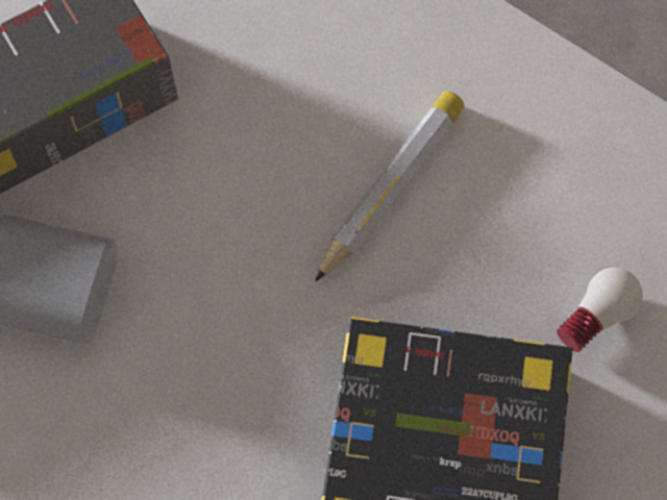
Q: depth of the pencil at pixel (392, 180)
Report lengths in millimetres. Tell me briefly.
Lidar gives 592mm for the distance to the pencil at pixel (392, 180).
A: 592mm, going by the figure you gave.
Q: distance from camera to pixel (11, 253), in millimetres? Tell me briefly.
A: Depth: 569mm.
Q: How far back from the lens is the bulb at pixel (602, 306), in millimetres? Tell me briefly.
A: Depth: 566mm.
